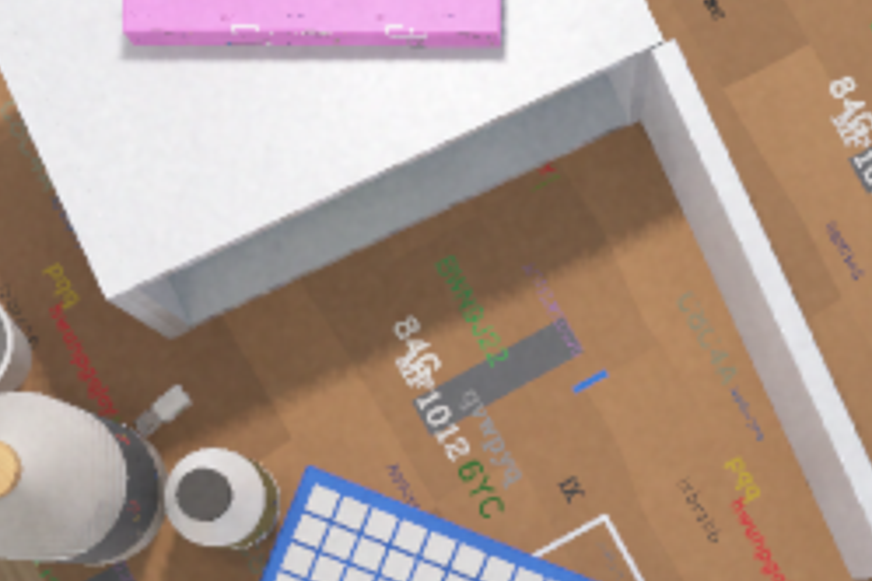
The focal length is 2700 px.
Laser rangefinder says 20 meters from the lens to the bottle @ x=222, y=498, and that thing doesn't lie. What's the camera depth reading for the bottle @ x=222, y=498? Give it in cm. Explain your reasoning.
20 meters can't be right, so I'll go by the picture.
Real span ~ 5.6 cm
Endpoints: (222, 449), (222, 547)
Span in pixels = 547 - 449 = 98 px
Distance from the camera = focal length * real span / span in pixels = 2700 * 5.6 / 98 = 154.3 cm
